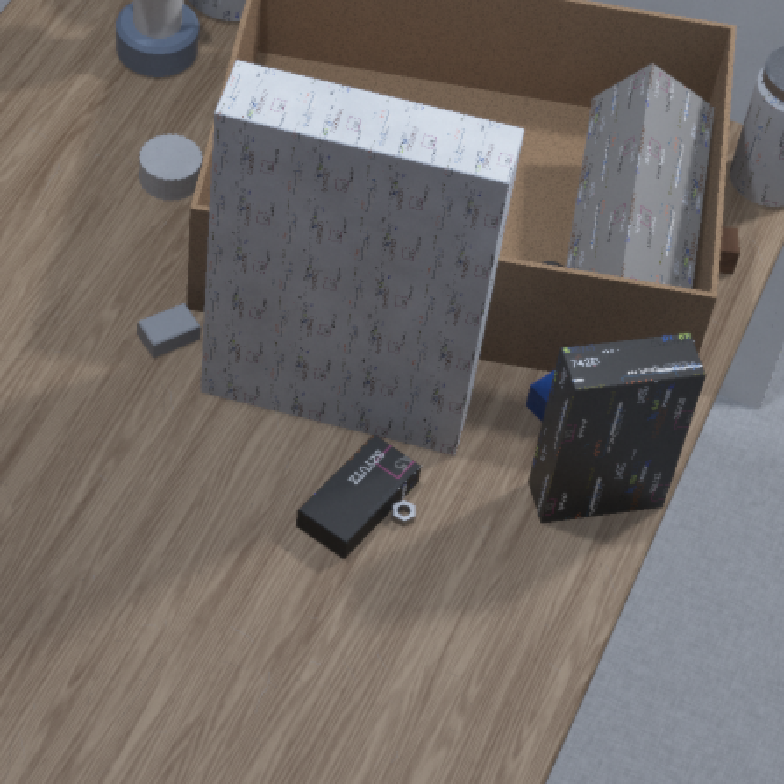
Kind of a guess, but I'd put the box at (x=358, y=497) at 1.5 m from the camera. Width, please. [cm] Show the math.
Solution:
Distance ≈ 172.0 cm
Edge pixels: (335, 474), (382, 519)
Apparent size = √((382 - 335)² + (519 - 474)²) = 65 px
Focal length ≈ 2330 px
Real size = distance × apparent size / focal length = 172.0 × 65 / 2330 = 4.8 cm
